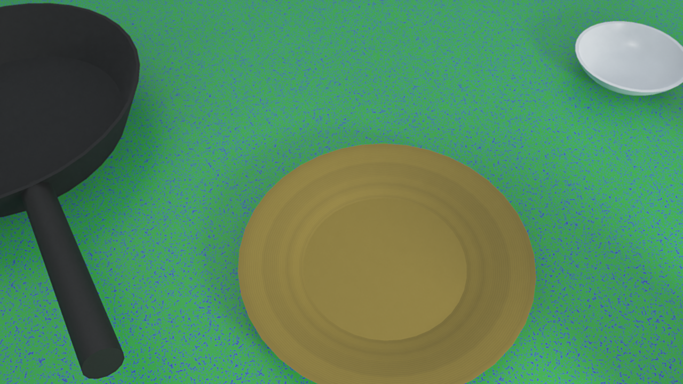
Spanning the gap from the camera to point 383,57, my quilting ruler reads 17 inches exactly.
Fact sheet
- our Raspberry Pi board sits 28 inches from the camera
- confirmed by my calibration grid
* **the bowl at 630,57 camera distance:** 16.5 inches
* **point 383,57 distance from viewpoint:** 17 inches
